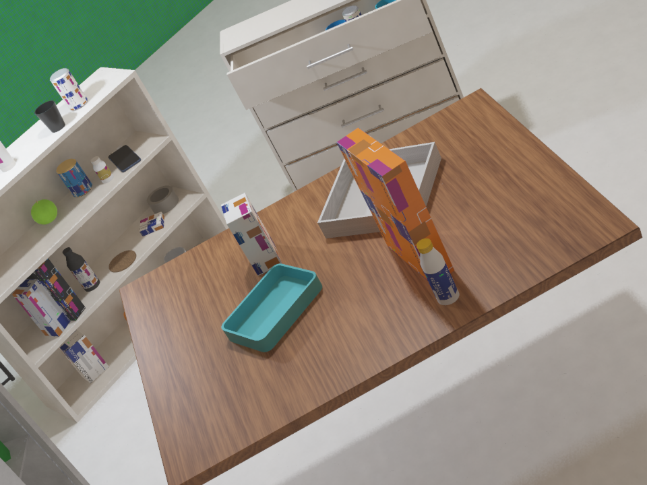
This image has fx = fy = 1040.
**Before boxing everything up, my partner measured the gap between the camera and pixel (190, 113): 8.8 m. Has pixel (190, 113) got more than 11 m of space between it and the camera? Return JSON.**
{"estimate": false}

